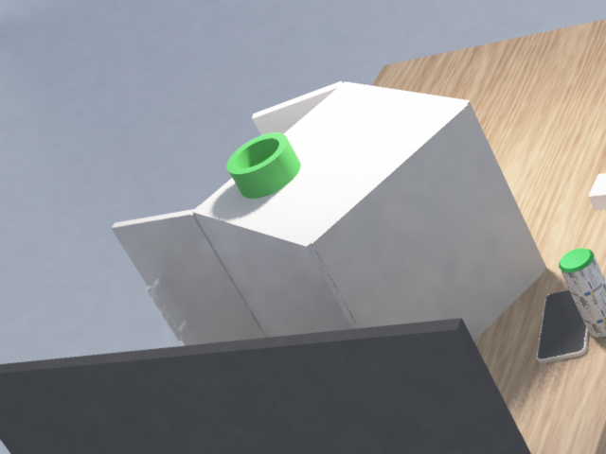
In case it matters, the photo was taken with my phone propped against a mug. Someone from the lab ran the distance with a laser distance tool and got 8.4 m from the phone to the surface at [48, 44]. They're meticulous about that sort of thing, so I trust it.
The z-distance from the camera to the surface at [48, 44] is 8.4 m.
